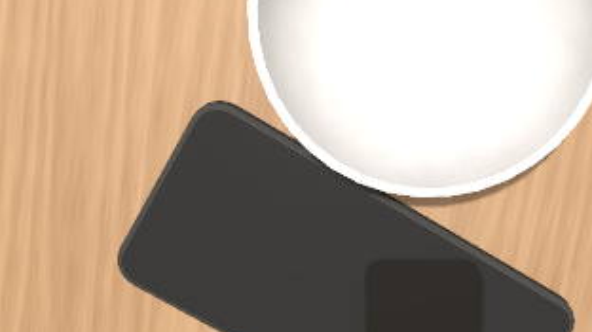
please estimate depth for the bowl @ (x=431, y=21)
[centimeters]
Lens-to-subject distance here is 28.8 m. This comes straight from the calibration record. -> It looks closer to 28.8 cm, so I'd double-check that 28.8 m.
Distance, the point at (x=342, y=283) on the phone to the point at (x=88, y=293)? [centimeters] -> 9.6 cm
